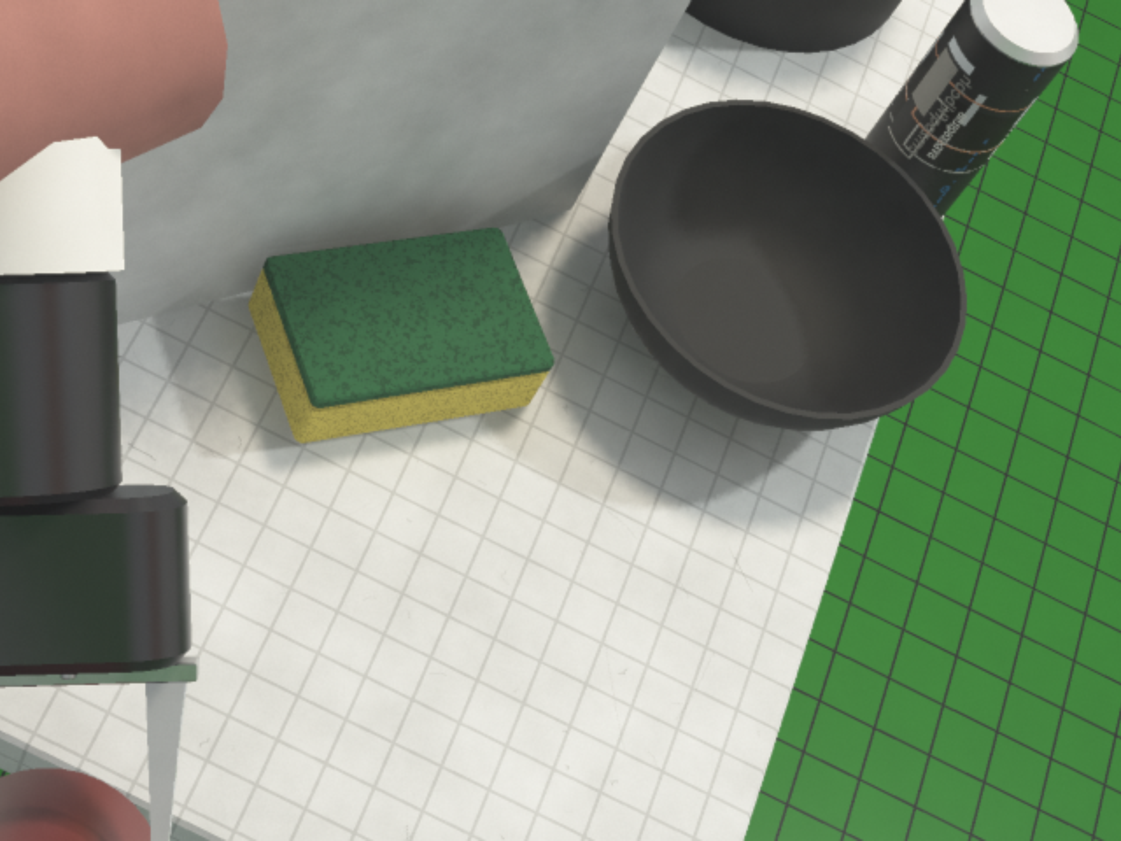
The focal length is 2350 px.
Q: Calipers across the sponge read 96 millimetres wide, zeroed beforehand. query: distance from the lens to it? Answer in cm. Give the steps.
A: Actual span = 9.6 cm (given)
Edge pixels: (386, 242), (416, 422)
Span in the image = √((416 − 386)² + (422 − 242)²) = 182 px
Distance = focal length × actual span ÷ span in the image = 2350 × 9.6 ÷ 182 = 124.0 cm
